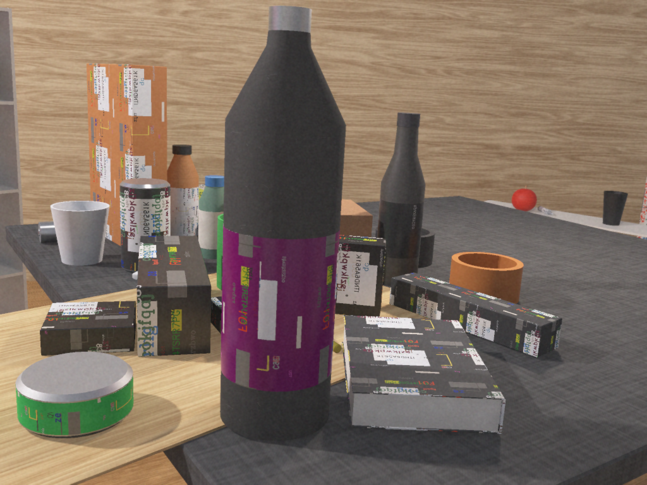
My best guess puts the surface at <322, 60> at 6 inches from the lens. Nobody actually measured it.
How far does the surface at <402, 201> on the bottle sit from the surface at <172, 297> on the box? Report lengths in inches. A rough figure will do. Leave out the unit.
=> 14
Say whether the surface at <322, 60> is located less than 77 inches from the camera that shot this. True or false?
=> false
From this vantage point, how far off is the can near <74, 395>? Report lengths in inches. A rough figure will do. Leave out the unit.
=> 19
